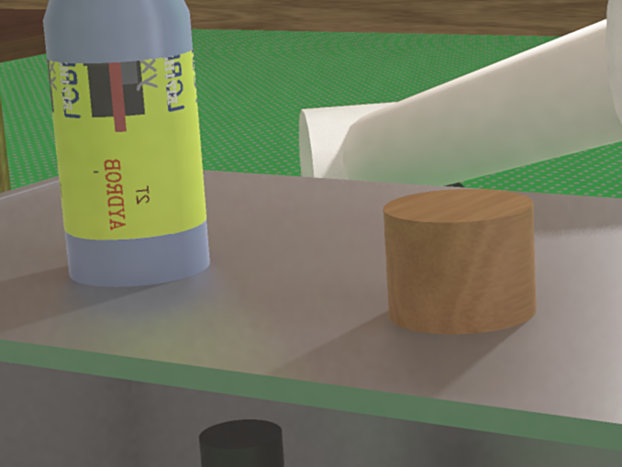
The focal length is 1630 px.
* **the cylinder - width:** 0.041 metres
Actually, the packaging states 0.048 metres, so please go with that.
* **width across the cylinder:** 0.048 metres
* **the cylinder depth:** 0.515 metres
